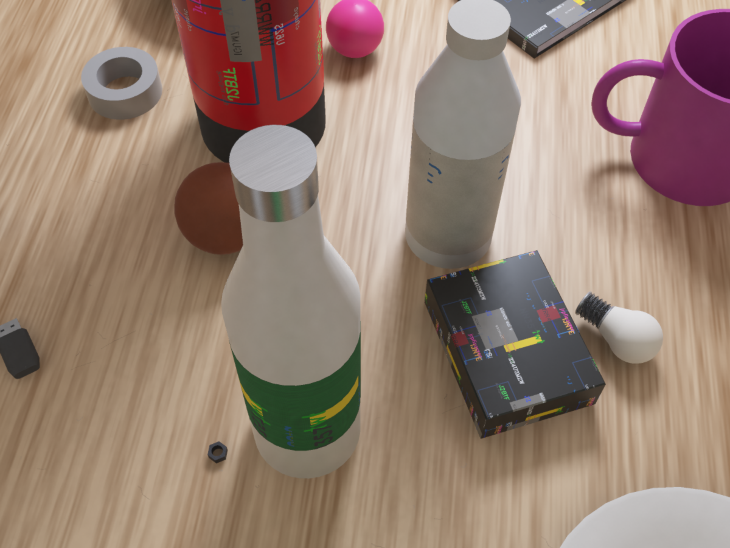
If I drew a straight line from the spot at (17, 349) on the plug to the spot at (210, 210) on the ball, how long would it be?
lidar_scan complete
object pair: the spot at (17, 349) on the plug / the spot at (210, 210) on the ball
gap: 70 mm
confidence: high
70 mm
